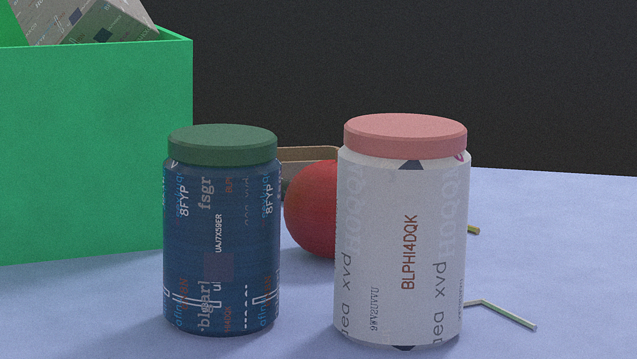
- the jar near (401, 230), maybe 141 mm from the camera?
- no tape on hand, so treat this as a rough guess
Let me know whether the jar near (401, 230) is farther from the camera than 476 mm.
yep

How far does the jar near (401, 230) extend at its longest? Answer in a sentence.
Along its longest axis, the jar near (401, 230) measures 162 mm.

